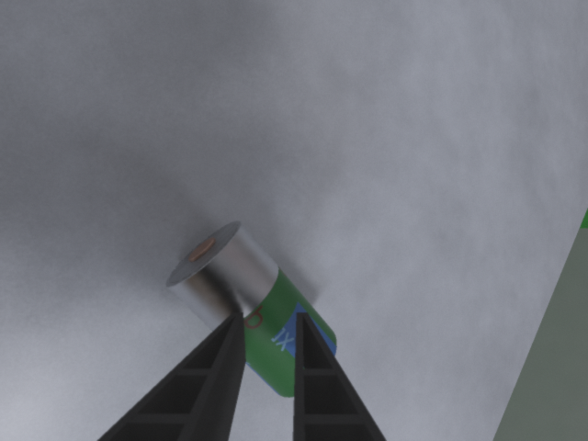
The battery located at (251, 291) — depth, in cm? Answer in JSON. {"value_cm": 10}
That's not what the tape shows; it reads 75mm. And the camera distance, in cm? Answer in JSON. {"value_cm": 7.5}
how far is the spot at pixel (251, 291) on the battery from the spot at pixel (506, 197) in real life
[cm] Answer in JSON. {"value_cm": 16.9}
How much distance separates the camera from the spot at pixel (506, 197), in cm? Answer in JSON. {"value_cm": 17.7}
